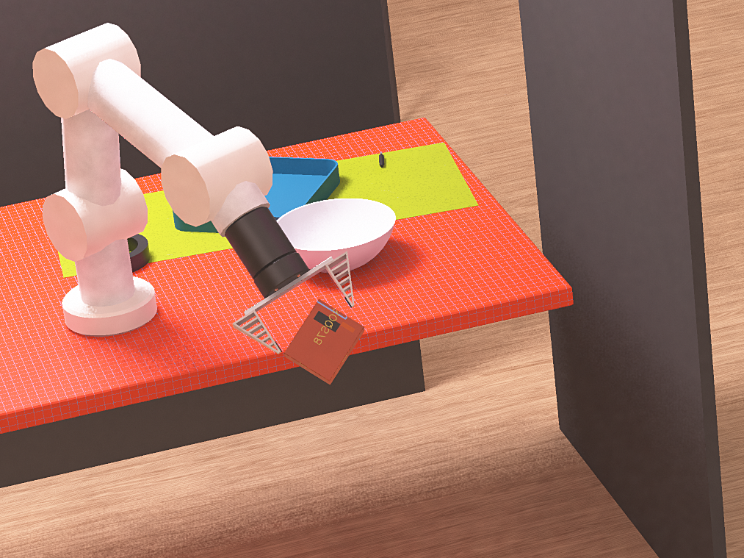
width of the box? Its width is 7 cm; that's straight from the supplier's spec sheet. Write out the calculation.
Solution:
Actual size ≈ 7.0 cm (as stated)
There's nothing to calculate: the width is 7.0 cm.
